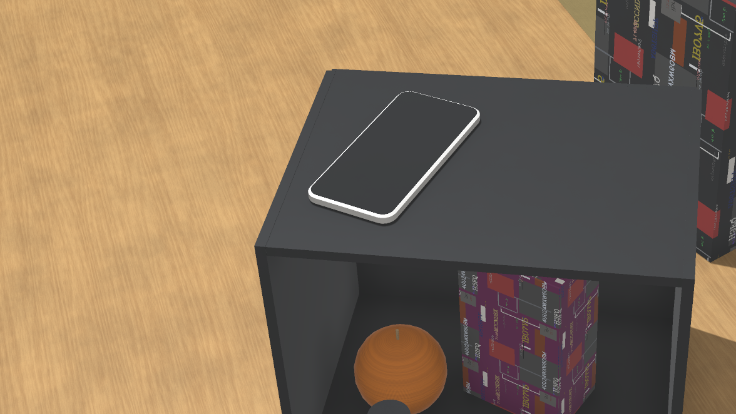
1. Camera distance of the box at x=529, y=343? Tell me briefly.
Its depth is about 110.9 centimetres.
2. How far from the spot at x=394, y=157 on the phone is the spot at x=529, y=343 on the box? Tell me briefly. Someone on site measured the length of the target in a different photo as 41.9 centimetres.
That's roughly 19.3 centimetres.
